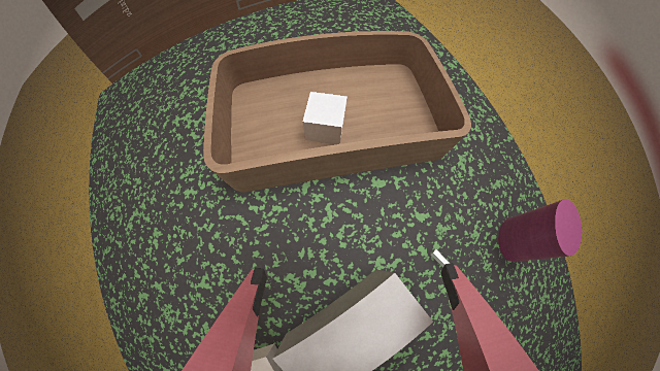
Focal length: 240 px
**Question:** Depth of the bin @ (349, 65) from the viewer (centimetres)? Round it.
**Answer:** About 26 cm.

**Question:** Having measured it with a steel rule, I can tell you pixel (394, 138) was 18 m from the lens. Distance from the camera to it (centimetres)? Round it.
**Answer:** Roughly 18 cm. The 18 m figure must have the wrong number or unit.

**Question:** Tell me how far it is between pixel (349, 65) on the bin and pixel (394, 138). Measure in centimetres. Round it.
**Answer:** Straight line: 14 cm.

